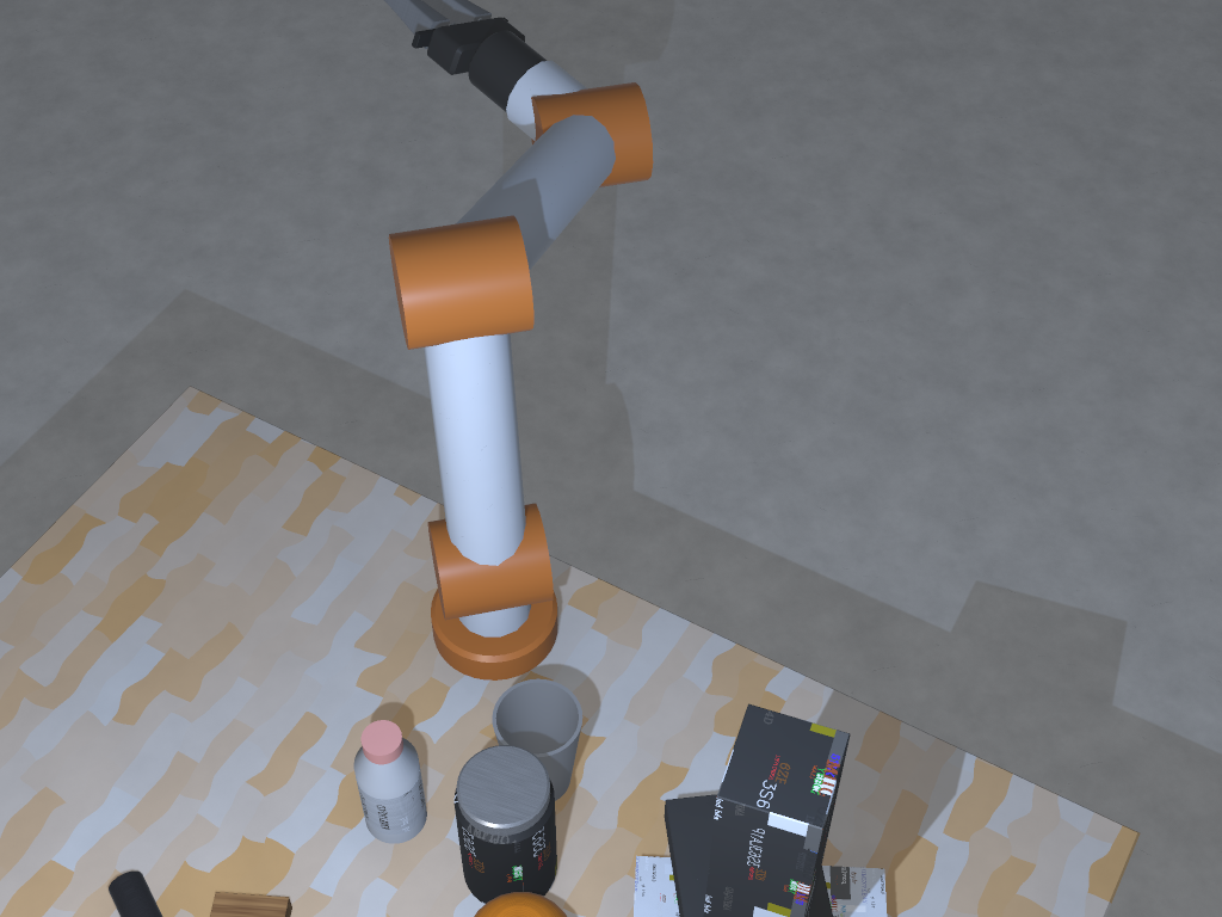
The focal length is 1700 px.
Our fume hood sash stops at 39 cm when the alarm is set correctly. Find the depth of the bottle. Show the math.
Real size ≈ 4.7 cm
Opposite edges: (358, 787), (421, 776)
Apparent size = sqrt((421 - 358)^2 + (787 - 776)^2) = 64 px
Depth = focal length * real size / apparent size = 1700 * 4.7 / 64 = 124.8 cm
